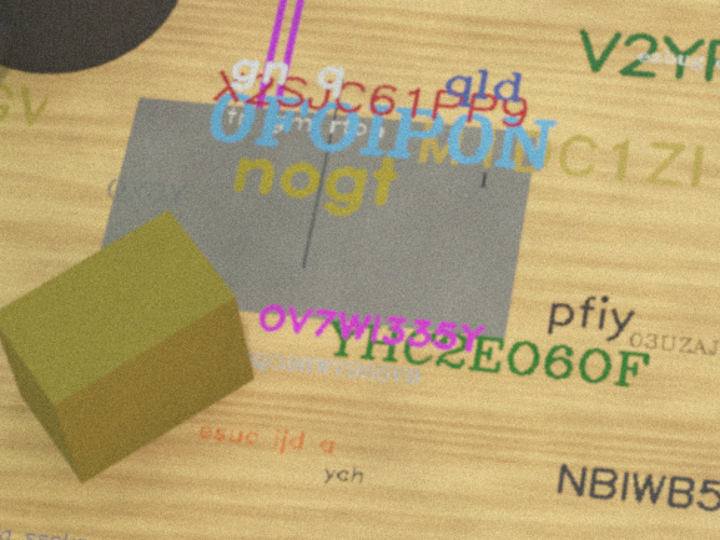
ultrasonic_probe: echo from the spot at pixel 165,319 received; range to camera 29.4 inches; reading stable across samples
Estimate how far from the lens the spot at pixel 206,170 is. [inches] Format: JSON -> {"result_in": 32.6}
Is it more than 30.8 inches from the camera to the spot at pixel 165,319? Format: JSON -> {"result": false}
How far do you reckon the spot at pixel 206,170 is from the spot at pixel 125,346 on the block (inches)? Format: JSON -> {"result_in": 3.9}
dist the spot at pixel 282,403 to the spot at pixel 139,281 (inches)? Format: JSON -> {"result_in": 2.3}
